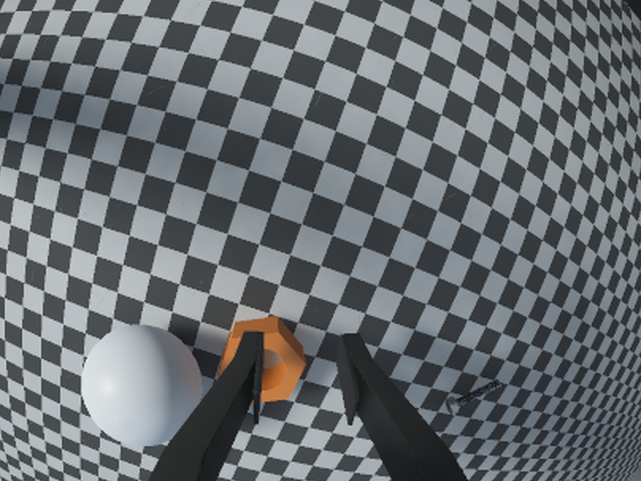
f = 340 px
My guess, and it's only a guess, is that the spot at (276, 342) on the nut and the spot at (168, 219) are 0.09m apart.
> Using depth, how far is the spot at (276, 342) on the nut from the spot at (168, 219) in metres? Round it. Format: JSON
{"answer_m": 0.08}
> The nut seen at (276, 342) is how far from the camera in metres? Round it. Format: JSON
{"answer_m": 0.15}
